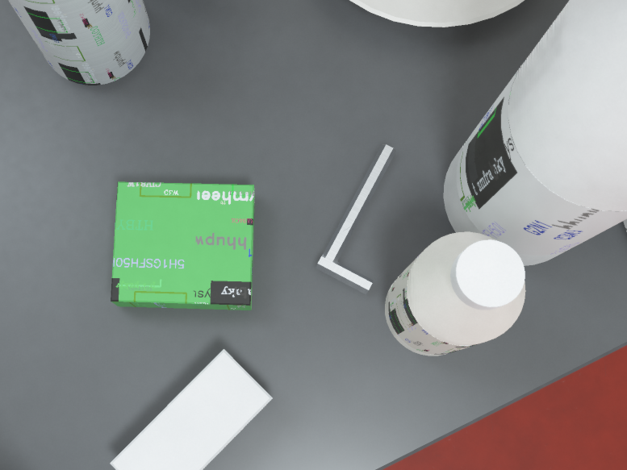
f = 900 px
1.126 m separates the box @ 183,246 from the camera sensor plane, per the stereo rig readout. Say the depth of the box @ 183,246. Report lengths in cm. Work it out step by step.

Distance = 112.6 cm (given)
There's nothing to calculate: the depth is 112.6 cm.
